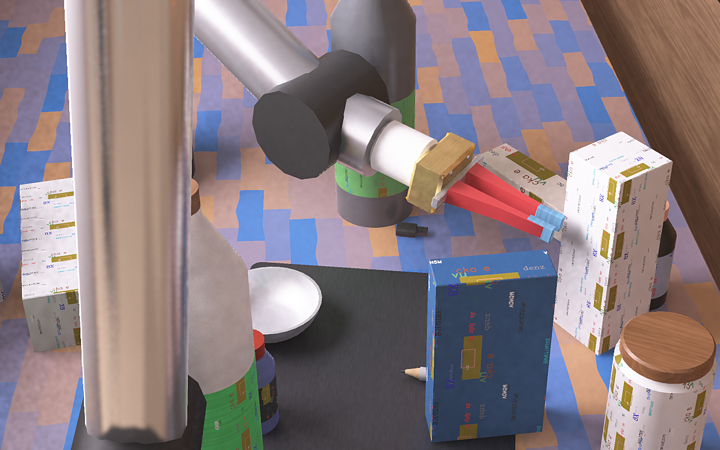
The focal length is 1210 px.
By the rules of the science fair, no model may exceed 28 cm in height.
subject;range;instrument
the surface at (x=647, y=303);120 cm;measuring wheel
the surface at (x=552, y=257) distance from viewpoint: 132.6 cm.
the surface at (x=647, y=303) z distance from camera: 120 cm.
